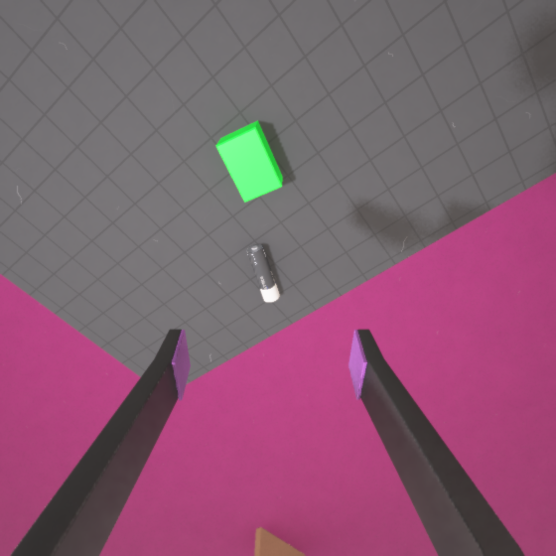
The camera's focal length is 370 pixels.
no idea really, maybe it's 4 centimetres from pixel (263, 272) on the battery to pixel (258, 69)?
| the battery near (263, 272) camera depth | 39 centimetres |
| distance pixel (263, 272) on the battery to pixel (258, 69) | 19 centimetres |
